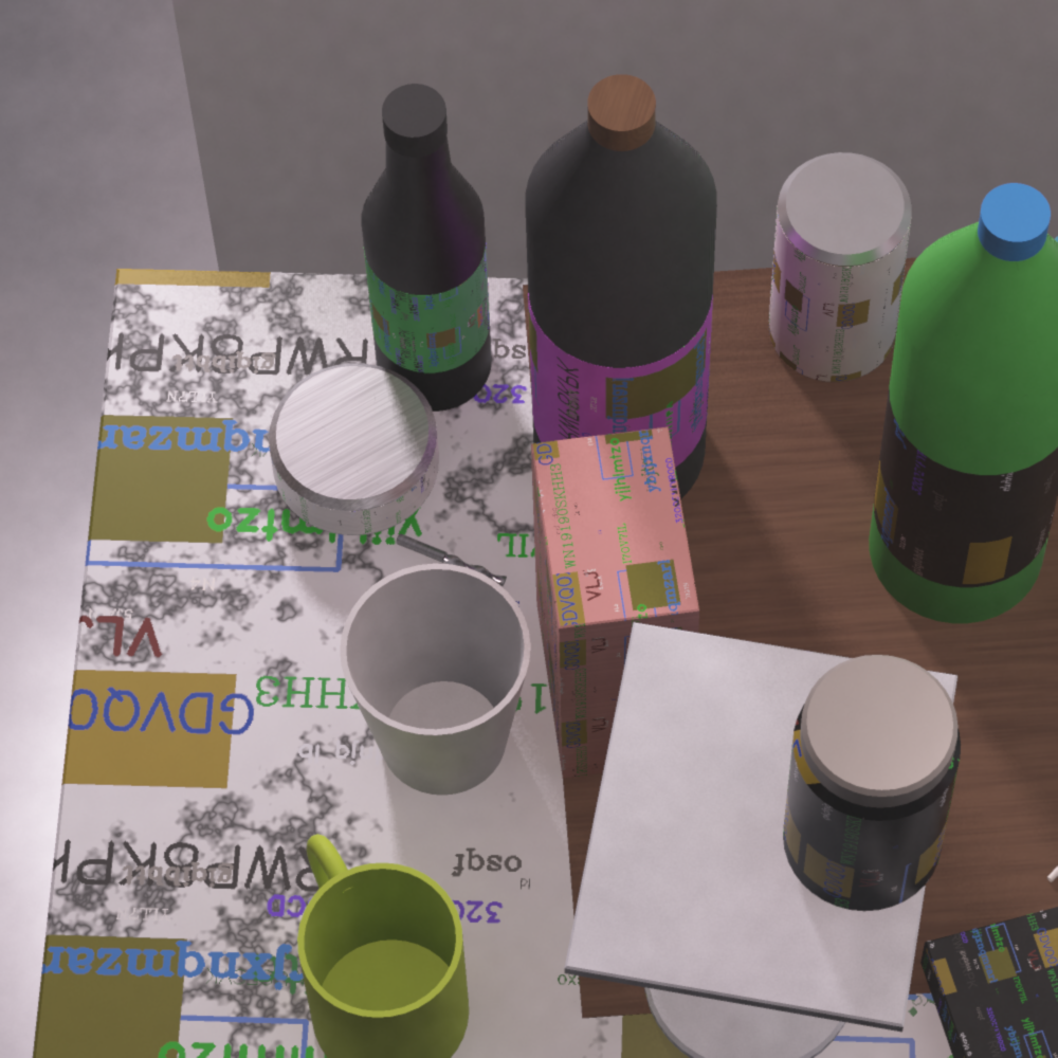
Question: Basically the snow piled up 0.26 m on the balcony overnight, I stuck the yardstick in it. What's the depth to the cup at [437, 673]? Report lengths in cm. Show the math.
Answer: Real size ~ 8.7 cm
Endpoints: (340, 651), (518, 700)
Apparent size = sqrt((518 - 340)**2 + (700 - 651)**2) = 185 px
Focal length ~ 3760 px
Distance from the camera = focal length * real size / apparent size = 3760 * 8.7 / 185 = 176.8 cm
